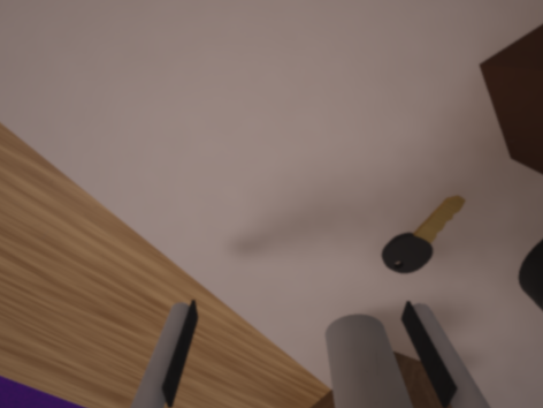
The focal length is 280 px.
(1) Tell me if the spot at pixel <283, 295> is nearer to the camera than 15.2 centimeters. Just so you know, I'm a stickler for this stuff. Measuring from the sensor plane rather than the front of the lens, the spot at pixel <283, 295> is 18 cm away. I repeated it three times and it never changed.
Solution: no
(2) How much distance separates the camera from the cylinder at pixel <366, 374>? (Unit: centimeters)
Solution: 15.3
